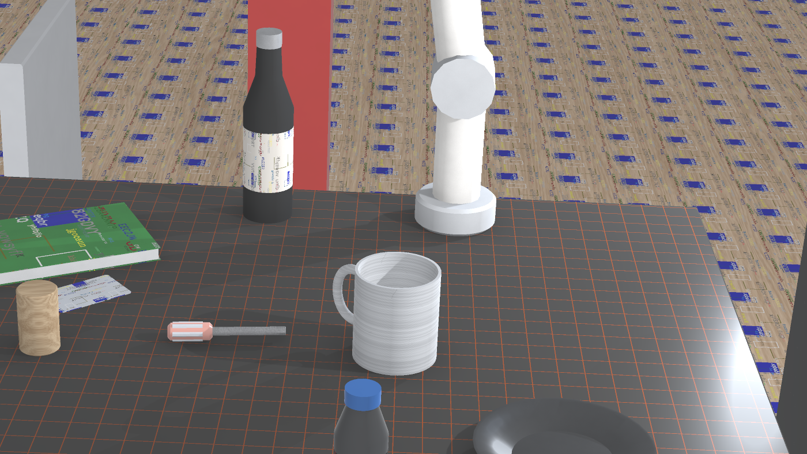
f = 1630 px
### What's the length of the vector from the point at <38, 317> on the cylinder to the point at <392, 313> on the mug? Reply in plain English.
About 0.35 m.

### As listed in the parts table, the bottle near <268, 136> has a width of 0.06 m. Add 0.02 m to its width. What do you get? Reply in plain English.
Going by the figure you gave, it's 0.08 m.

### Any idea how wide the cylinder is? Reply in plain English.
0.04 m

